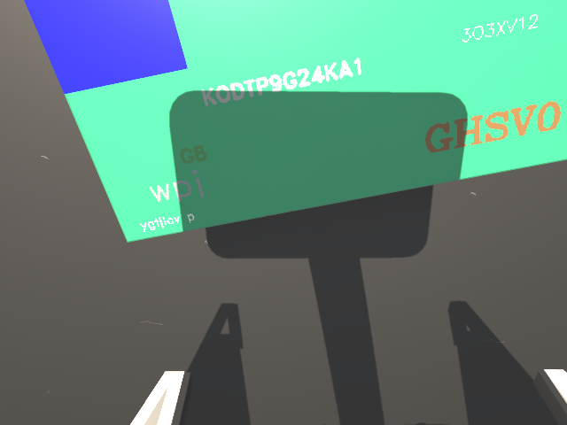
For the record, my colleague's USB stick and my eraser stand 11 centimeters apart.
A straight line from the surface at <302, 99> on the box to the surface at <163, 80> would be 3.6 centimeters long.
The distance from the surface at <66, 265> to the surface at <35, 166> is 4.2 centimeters.
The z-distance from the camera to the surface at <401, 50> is 10.7 centimeters.
